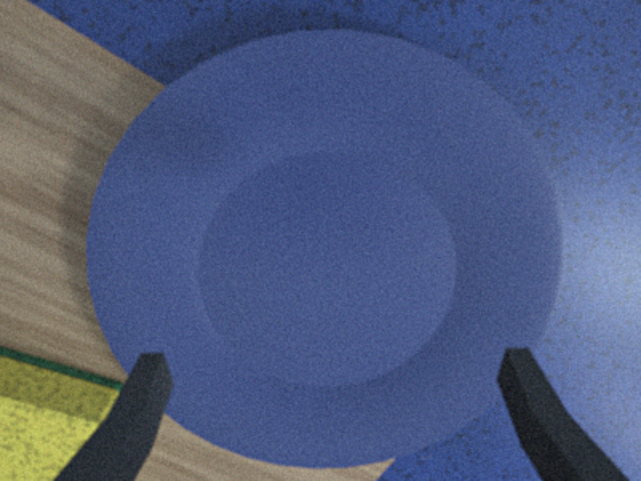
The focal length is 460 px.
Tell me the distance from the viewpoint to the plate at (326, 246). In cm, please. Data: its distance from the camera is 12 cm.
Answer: 12 cm
